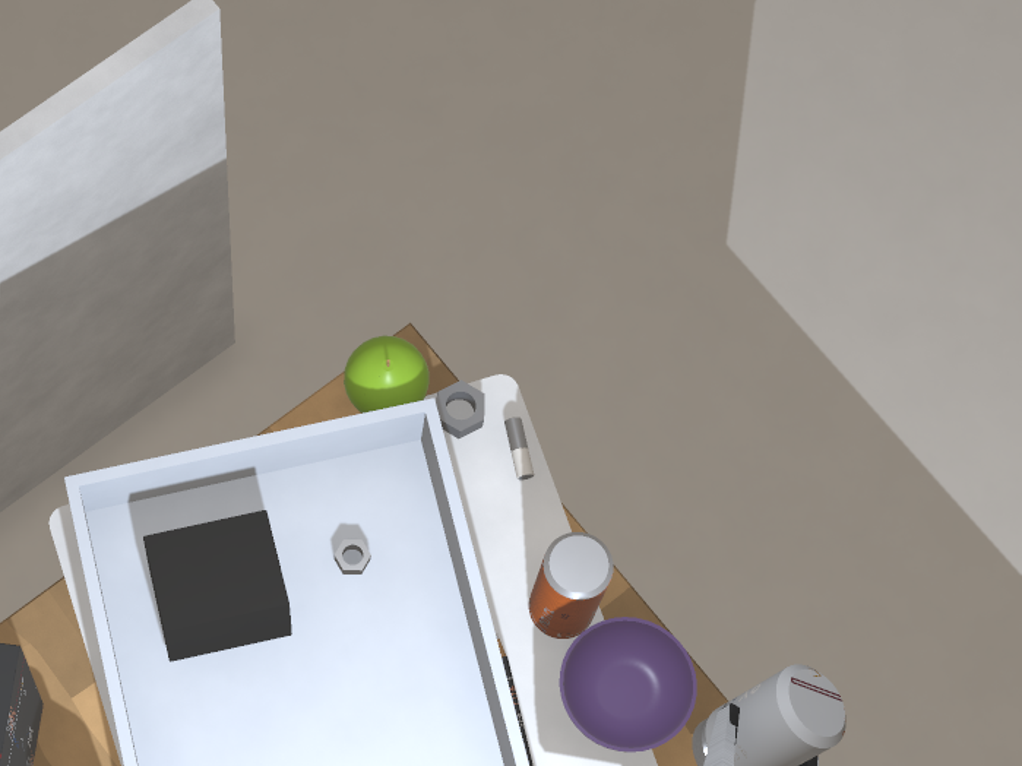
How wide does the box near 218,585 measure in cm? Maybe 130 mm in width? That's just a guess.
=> 10
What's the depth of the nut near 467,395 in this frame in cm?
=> 217
